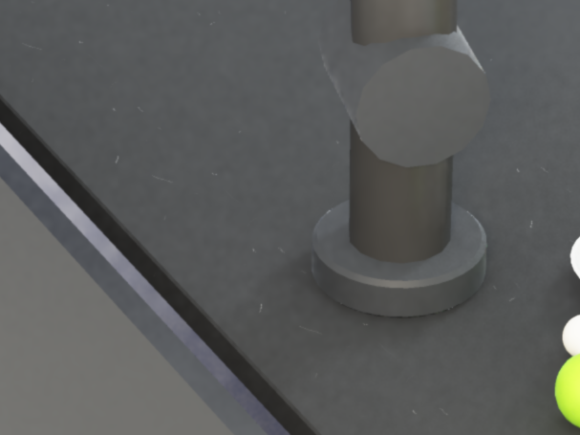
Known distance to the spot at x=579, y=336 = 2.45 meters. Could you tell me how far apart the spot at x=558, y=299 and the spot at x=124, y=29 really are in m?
0.54
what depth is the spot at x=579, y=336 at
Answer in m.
2.45
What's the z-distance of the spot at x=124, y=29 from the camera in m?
2.88
